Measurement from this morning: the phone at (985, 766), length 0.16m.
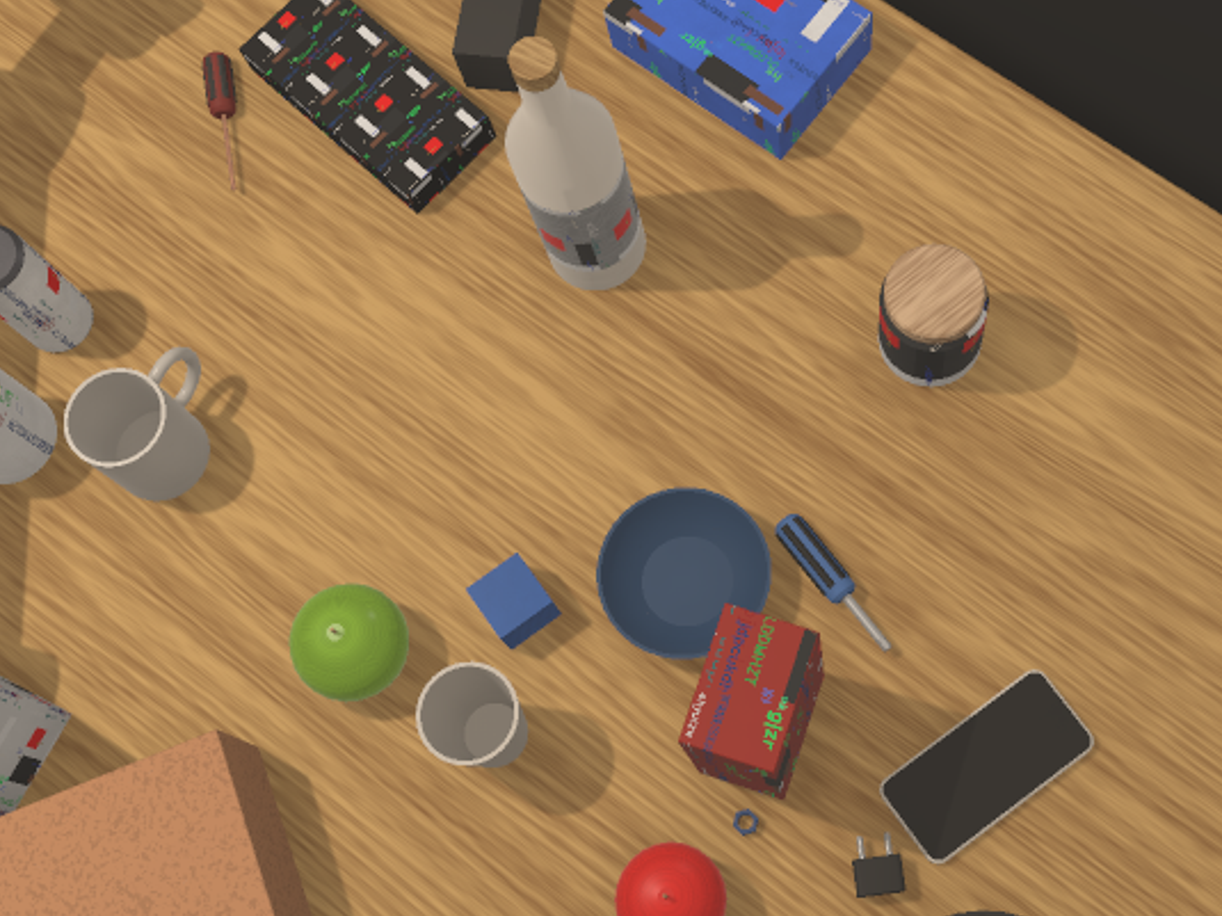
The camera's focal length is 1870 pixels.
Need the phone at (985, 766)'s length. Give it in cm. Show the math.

True size ~ 16.0 cm, as given
No estimate is needed, so the answer is 16.0 cm.
